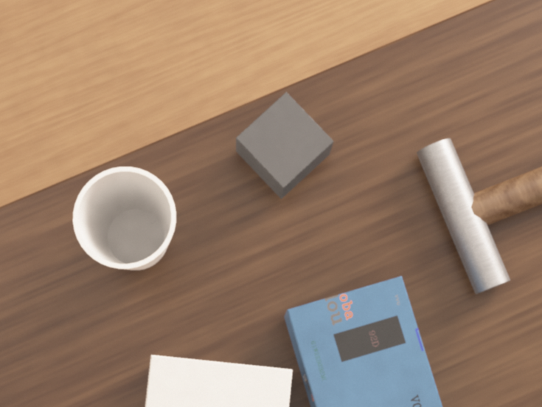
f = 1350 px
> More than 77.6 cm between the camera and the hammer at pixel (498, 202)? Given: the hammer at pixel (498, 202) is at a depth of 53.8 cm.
no
